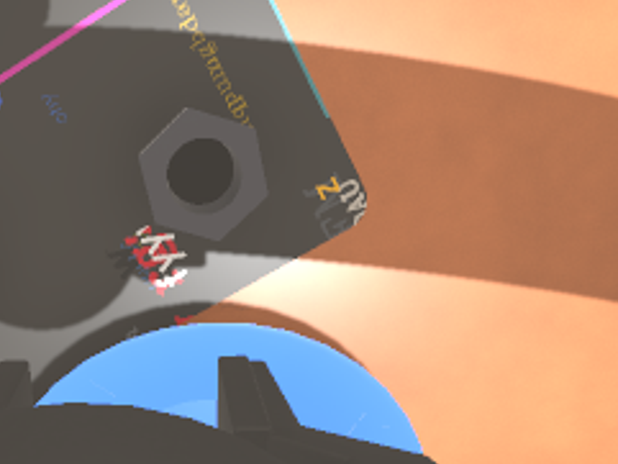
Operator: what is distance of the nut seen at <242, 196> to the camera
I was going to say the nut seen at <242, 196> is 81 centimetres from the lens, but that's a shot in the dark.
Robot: 19 centimetres
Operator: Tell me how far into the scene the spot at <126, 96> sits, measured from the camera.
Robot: 19.3 centimetres
